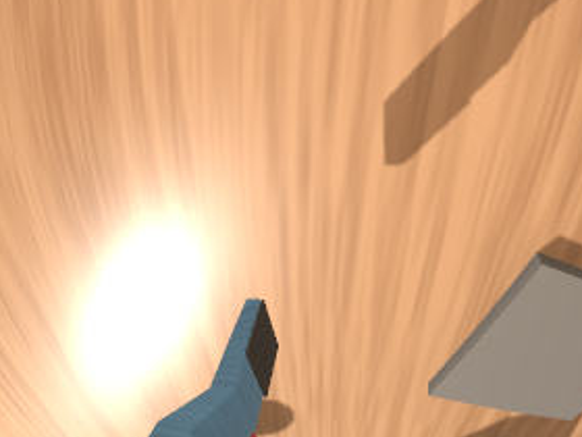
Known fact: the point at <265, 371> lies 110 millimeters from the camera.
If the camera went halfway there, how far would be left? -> 55 millimeters.
